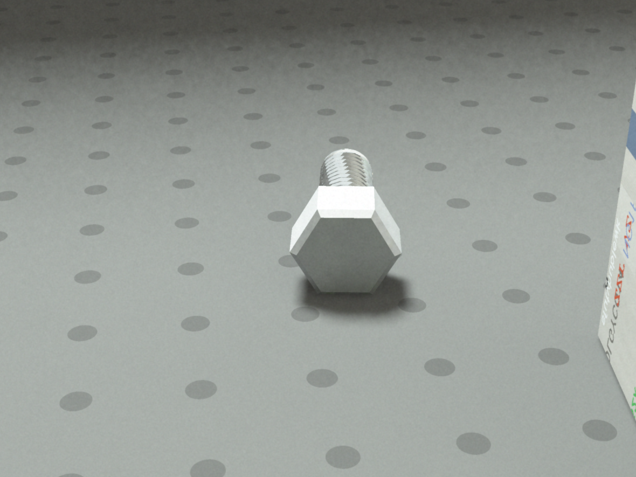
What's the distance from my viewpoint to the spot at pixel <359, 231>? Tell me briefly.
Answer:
The depth is 256 mm.
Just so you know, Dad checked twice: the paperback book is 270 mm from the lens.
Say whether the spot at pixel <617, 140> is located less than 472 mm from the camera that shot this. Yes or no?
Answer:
Yes
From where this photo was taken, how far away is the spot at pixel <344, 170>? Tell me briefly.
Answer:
It's roughly 288 mm from the lens.
